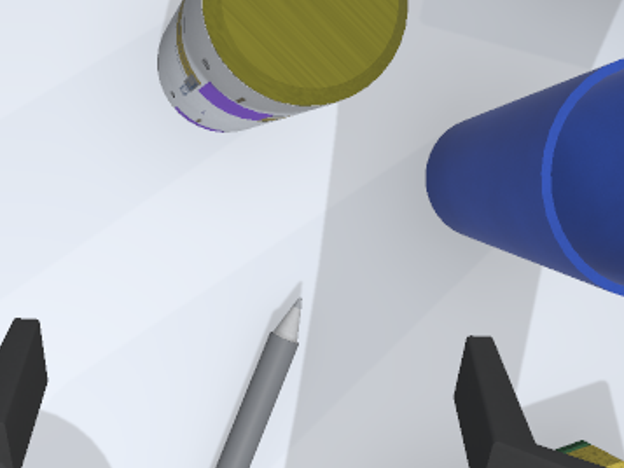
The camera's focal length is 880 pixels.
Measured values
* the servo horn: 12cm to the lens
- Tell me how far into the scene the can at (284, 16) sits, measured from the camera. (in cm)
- 21 cm
